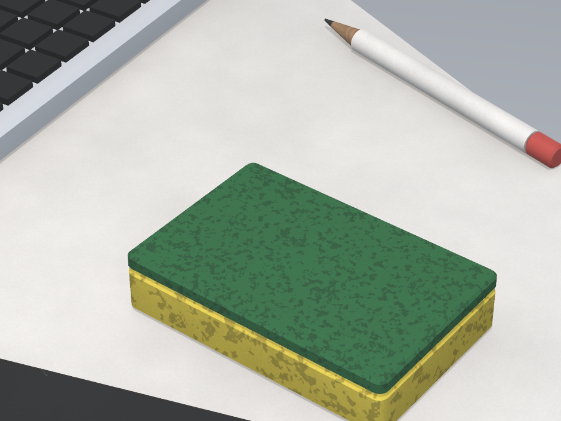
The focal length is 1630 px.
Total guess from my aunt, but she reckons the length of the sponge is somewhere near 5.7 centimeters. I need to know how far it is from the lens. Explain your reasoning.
Real span ≈ 11.3 cm
Opposite edges: (176, 217), (453, 362)
Apparent span = √((453 - 176)² + (362 - 217)²) = 313 px
Depth = focal length · real span / apparent span = 1630 · 11.3 / 313 = 58.8 cm
